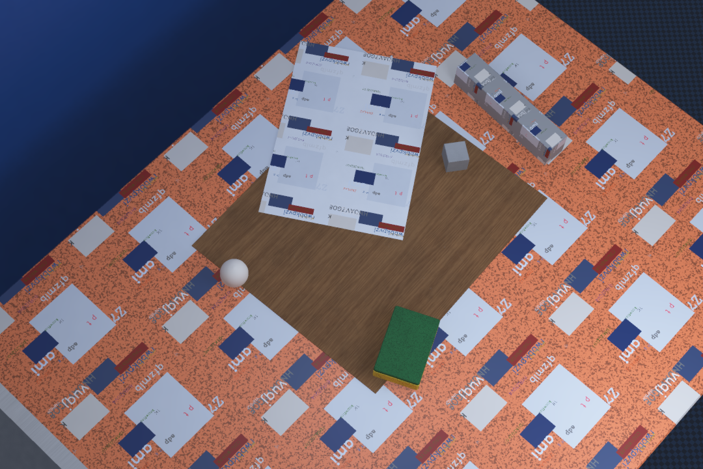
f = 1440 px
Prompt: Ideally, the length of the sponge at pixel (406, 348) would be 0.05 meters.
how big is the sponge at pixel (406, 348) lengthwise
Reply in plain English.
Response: The span of the sponge at pixel (406, 348) along its longest direction is 0.1 meters.

